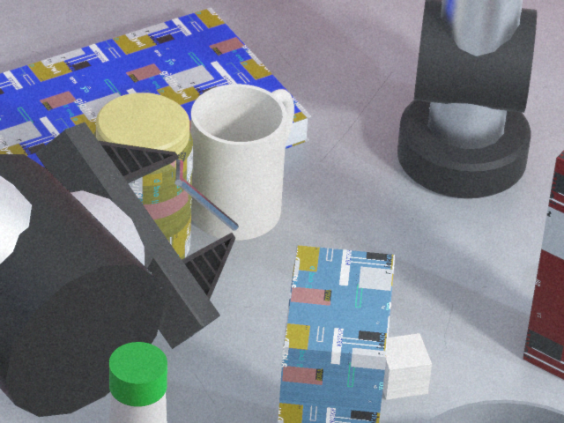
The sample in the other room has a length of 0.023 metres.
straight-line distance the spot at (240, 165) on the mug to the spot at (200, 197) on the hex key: 0.12 metres.
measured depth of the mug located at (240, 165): 1.64 metres.
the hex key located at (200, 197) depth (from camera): 1.53 metres.
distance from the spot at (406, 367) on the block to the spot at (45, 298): 0.4 metres.
